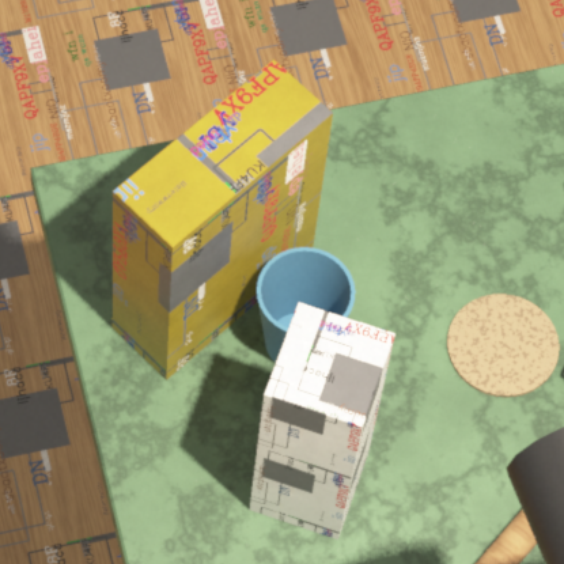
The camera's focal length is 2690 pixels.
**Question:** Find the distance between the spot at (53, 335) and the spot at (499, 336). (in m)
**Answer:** 0.96

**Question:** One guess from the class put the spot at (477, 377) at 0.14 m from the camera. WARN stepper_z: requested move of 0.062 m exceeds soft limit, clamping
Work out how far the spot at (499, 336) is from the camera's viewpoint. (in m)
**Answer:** 2.08

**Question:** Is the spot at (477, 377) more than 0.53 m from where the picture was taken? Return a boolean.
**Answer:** true

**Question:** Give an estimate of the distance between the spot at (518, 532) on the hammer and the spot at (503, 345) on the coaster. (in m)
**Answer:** 0.16

